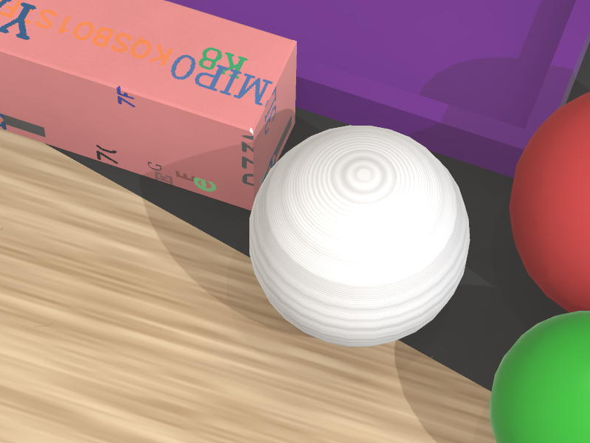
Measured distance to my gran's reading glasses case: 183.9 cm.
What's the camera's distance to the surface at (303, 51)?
66.8 cm.
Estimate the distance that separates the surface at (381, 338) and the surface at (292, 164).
5.8 cm.
